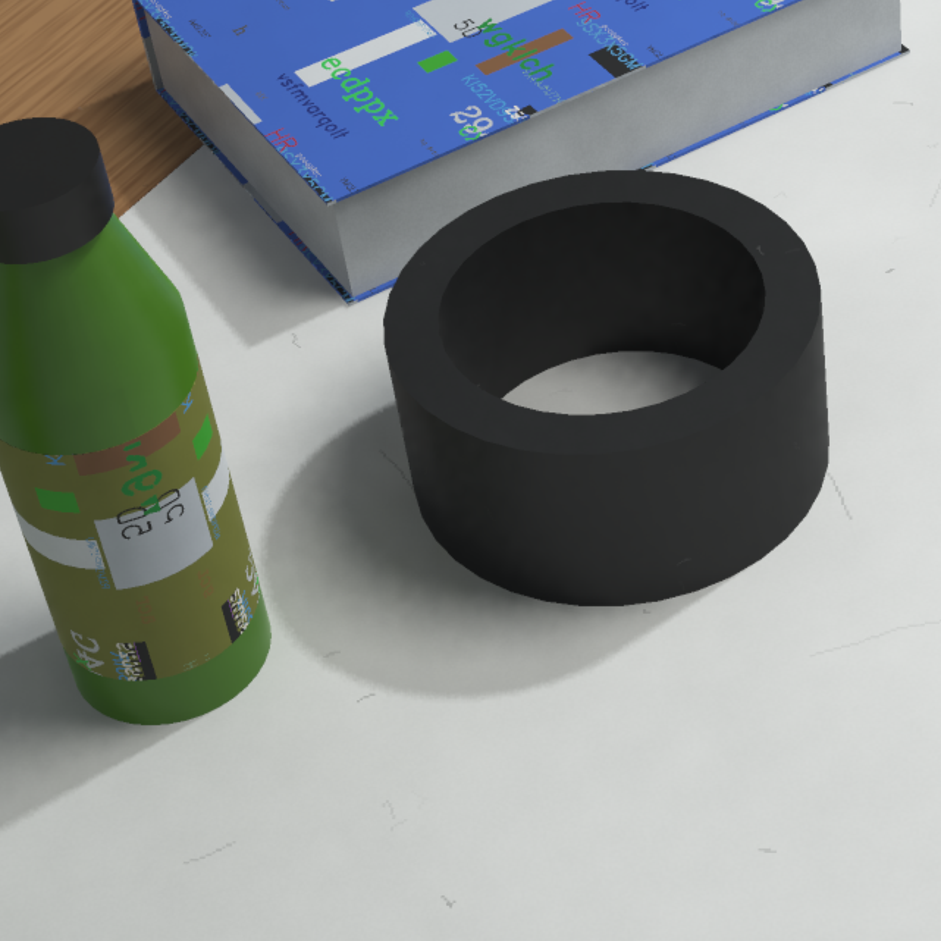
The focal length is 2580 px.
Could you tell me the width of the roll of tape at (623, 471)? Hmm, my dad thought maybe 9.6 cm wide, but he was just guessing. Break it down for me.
Depth ≈ 58.7 cm
Endpoints: (400, 416), (824, 360)
Apparent size = √((824 − 400)² + (416 − 360)²) = 428 px
Actual size = depth × apparent size ÷ focal length = 58.7 × 428 ÷ 2580 = 9.7 cm
